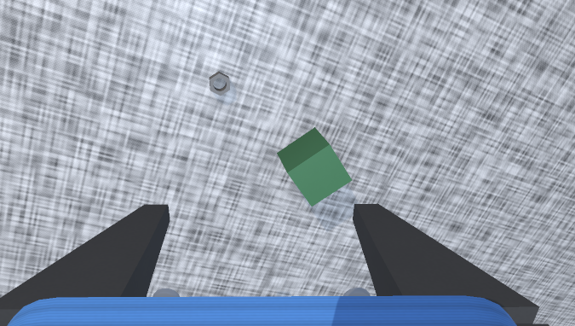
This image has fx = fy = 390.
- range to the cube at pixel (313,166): 196 mm
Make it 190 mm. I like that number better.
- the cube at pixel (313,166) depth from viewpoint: 196 mm
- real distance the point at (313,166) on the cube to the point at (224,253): 85 mm
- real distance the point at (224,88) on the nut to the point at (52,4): 82 mm
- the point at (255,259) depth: 244 mm
